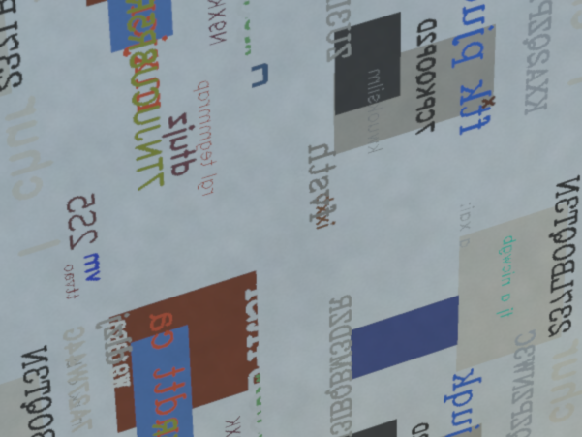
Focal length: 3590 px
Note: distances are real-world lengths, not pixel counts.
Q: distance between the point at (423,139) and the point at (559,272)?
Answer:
75 mm.
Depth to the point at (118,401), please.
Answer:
894 mm.
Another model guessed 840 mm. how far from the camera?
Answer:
894 mm.
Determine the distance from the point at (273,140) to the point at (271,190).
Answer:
17 mm.
